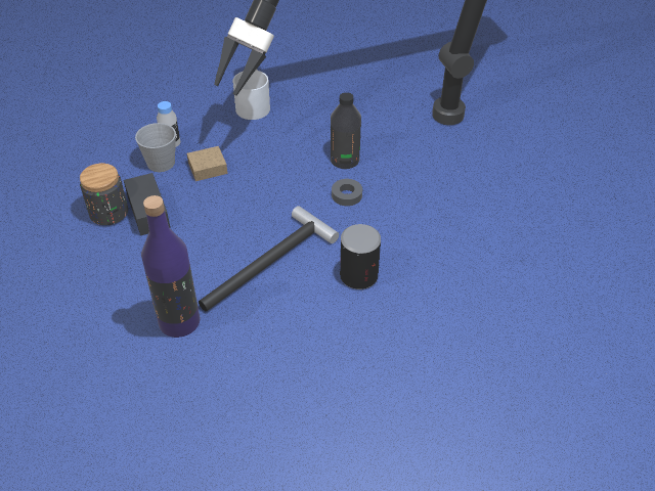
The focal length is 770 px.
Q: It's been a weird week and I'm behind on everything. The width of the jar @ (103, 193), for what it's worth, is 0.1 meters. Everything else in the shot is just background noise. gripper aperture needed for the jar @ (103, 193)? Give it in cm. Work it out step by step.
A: Actual size ≈ 10.0 cm (given)
Answer: 10.0 cm
